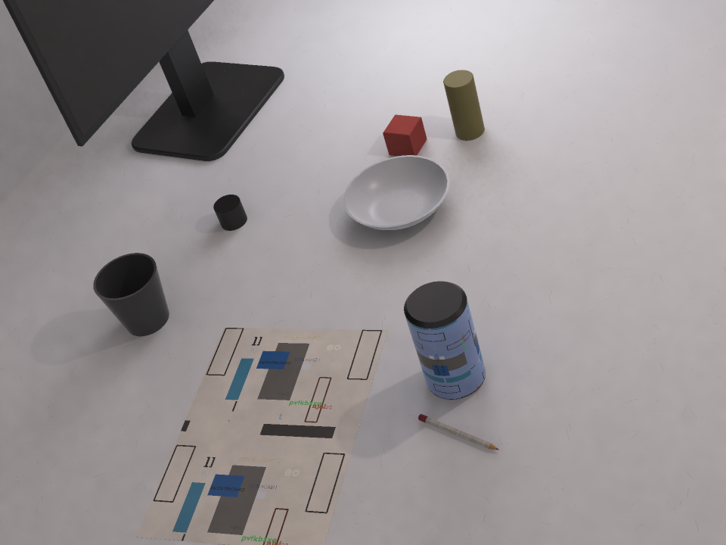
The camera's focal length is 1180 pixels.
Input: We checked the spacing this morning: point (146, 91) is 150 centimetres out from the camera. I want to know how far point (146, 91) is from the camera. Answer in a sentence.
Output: Point (146, 91) has a depth from the camera of 150 centimetres.
